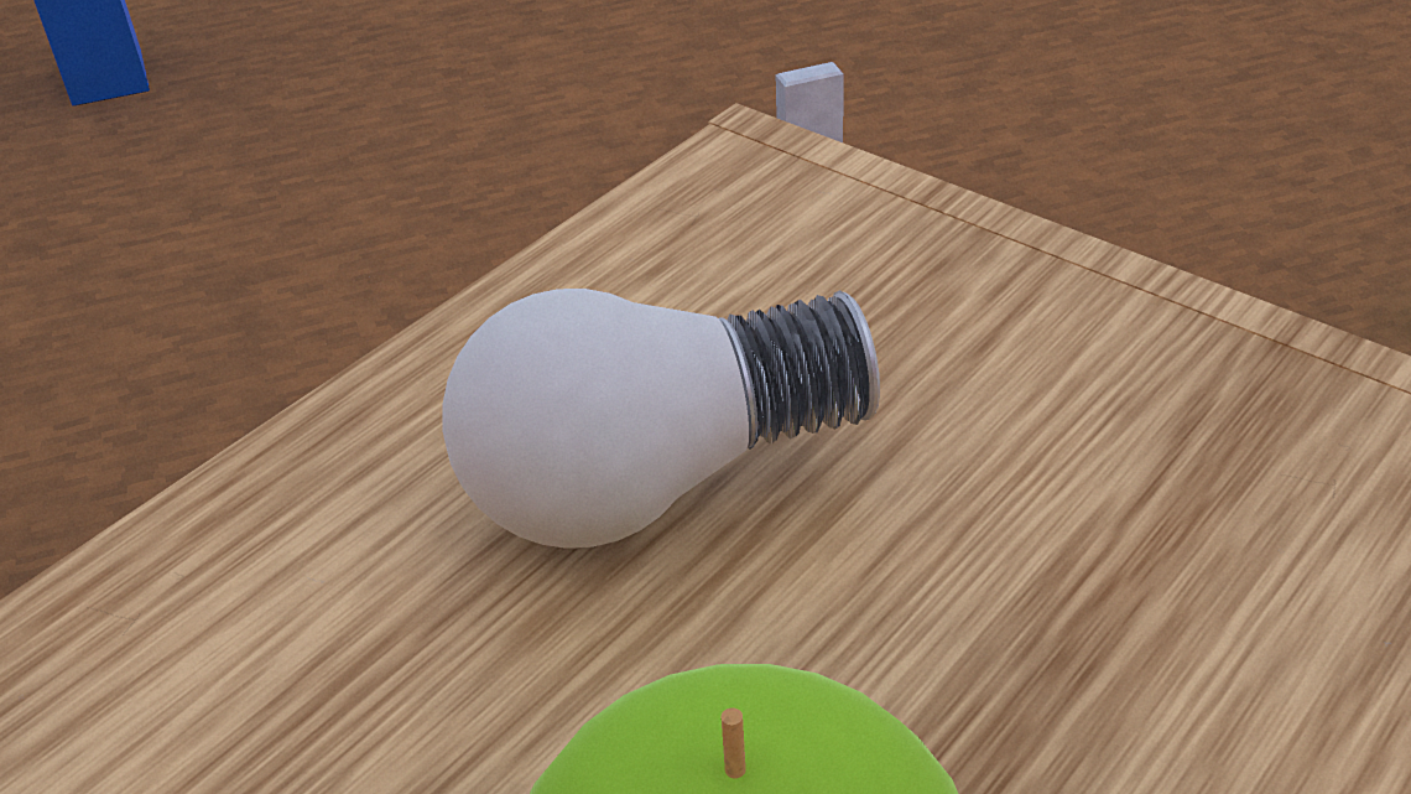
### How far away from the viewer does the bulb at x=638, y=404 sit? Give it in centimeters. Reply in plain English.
27.2 cm.

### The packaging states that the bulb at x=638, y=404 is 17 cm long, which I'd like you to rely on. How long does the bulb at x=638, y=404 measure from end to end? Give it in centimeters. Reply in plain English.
It's 17 cm long.

